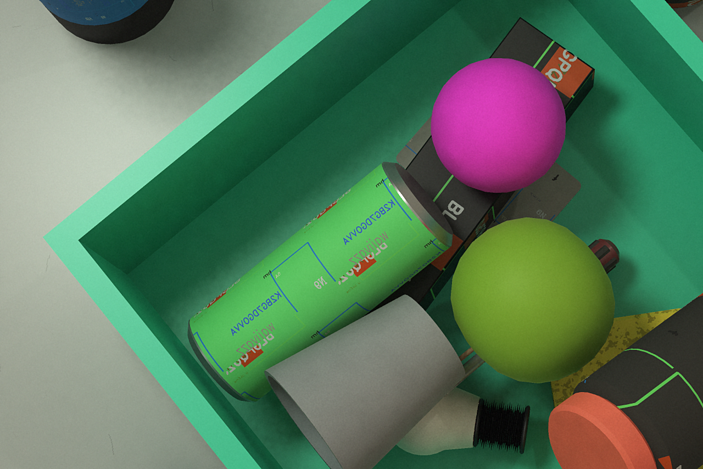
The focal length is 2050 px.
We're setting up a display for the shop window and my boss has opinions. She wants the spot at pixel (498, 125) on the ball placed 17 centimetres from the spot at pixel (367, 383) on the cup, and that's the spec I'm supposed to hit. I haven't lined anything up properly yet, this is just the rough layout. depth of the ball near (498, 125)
Approx. 98.2 centimetres.
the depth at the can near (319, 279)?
Approx. 98.9 centimetres.
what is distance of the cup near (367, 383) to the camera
Approx. 96.5 centimetres.
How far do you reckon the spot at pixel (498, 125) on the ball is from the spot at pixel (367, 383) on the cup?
Approx. 13.9 centimetres.
